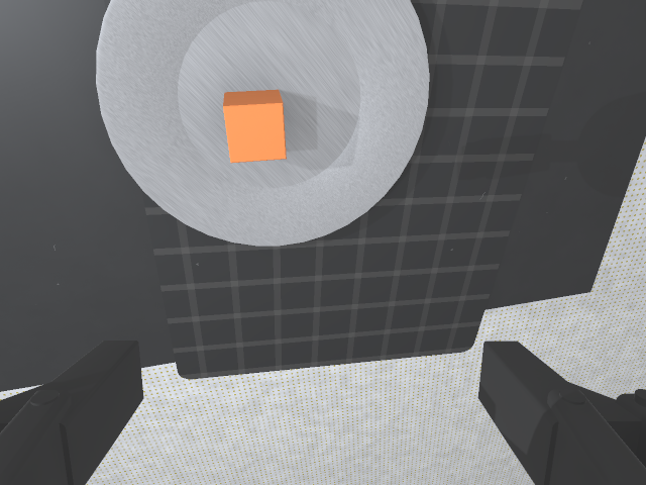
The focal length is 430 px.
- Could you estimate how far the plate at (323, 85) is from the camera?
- 13.2 inches
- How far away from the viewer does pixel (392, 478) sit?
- 96.3 inches
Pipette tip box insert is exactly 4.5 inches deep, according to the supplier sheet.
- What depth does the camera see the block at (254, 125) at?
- 11.9 inches
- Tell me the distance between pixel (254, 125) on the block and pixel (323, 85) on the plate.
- 2.8 inches
